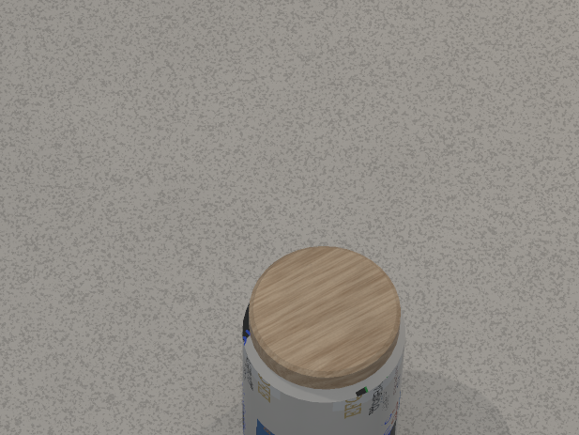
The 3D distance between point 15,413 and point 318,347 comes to 0.2 metres.
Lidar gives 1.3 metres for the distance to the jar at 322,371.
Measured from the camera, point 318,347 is 1.3 metres away.
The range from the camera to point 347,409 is 1.3 metres.
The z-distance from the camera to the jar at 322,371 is 1.3 metres.
